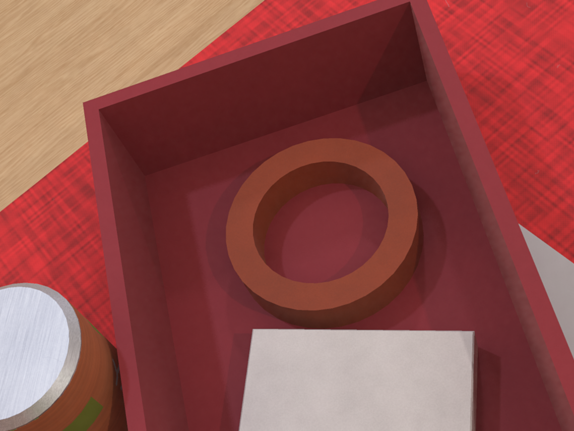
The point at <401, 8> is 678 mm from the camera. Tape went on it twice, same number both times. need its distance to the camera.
678 mm
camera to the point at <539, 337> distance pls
553 mm
